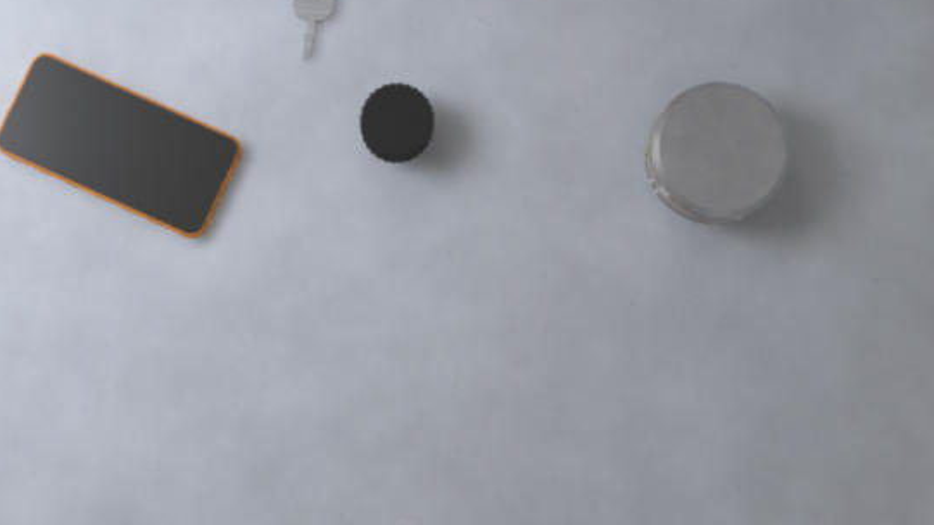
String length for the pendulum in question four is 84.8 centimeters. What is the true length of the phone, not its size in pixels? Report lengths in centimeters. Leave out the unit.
14.4
